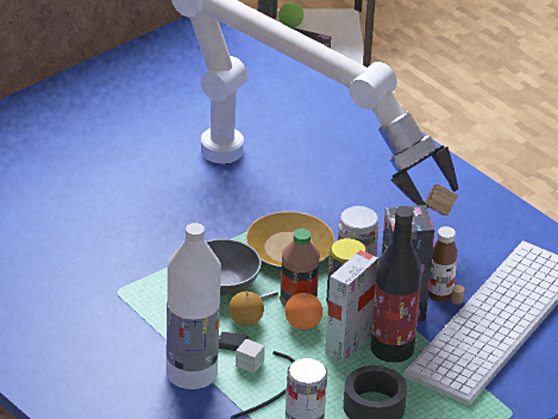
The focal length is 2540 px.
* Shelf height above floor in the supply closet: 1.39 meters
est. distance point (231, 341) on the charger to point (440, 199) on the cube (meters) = 0.47
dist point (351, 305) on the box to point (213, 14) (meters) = 0.65
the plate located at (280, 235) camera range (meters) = 4.6
